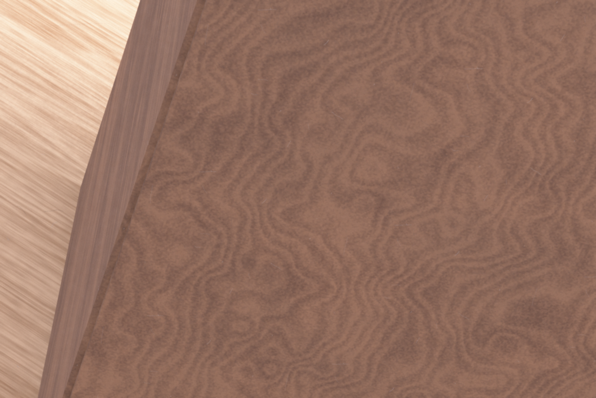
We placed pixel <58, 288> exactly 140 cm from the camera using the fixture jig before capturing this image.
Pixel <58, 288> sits 140 cm from the camera.
